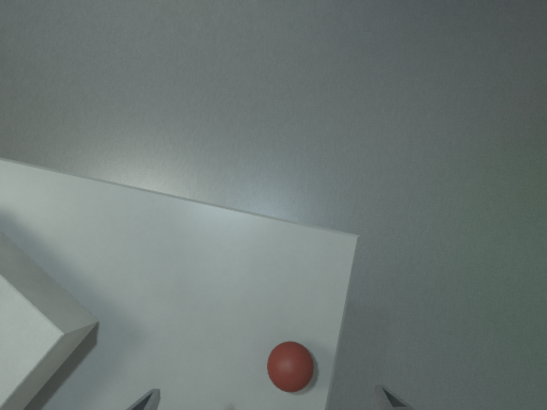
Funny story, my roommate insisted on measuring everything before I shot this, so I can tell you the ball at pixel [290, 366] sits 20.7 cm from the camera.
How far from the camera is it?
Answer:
20.7 cm
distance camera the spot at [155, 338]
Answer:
23.8 cm
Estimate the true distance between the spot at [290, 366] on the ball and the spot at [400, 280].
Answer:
81.1 cm
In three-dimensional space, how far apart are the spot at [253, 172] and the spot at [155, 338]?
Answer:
77.2 cm
